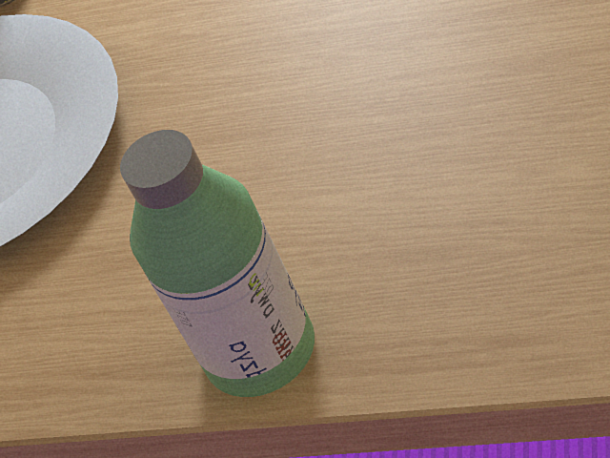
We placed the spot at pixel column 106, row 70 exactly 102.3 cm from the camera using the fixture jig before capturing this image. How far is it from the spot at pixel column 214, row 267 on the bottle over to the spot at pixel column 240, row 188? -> about 4.5 cm
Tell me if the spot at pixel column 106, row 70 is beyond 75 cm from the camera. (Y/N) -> Y
